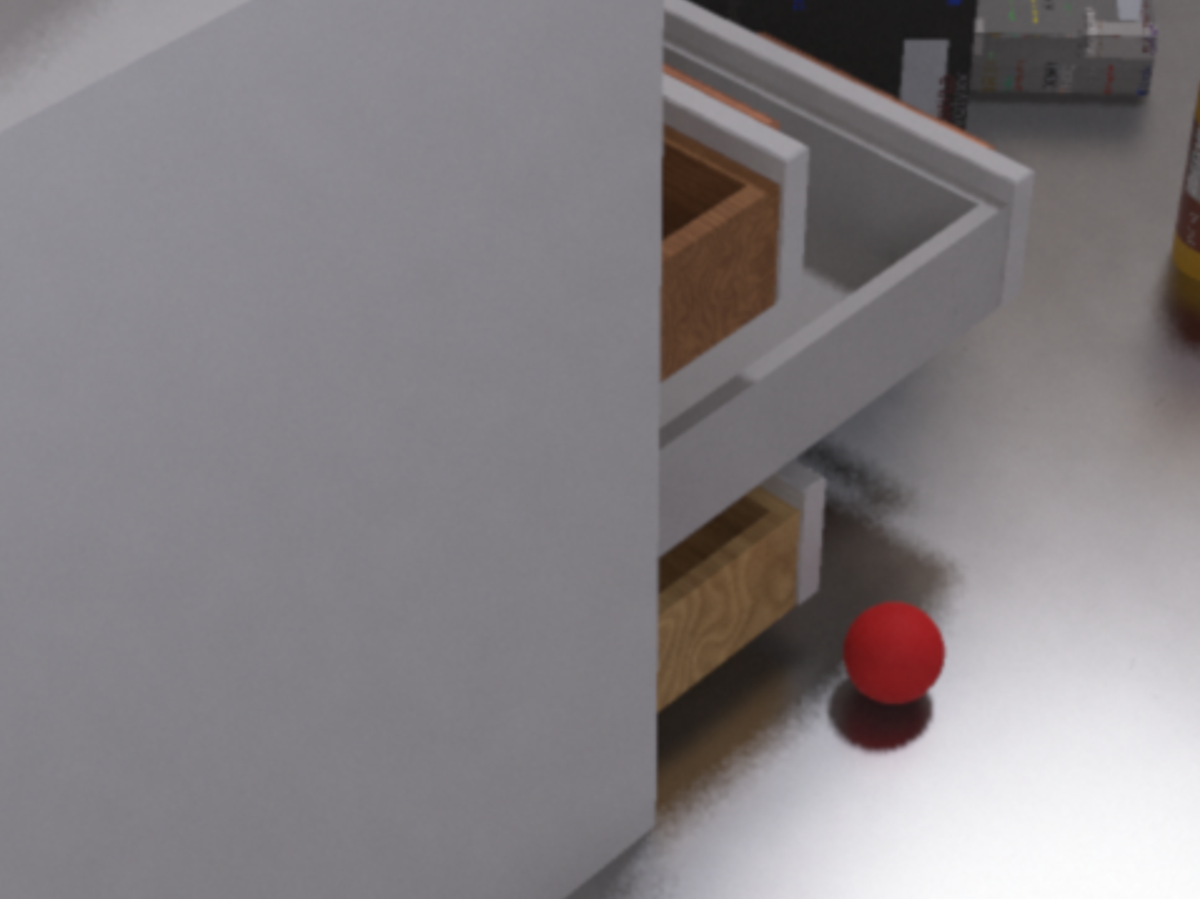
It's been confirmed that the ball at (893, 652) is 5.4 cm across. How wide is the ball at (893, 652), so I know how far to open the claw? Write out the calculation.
True size ≈ 5.4 cm (given)
No estimate is needed, so the answer is 5.4 cm.
